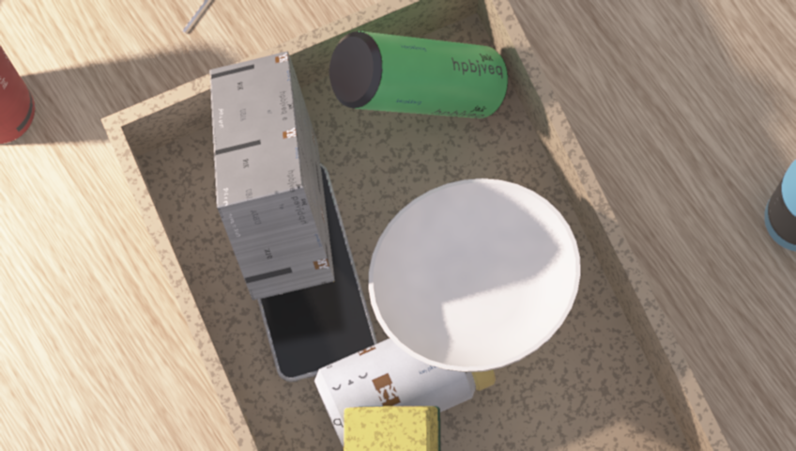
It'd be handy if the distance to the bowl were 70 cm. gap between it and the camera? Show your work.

Physical span ≈ 14.4 cm
Opposite edges: (369, 275), (579, 275)
Span in pixels = 579 - 369 = 210 px
Focal length ≈ 1840 px
Depth = focal length * physical span / span in pixels = 1840 * 14.4 / 210 = 126.2 cm
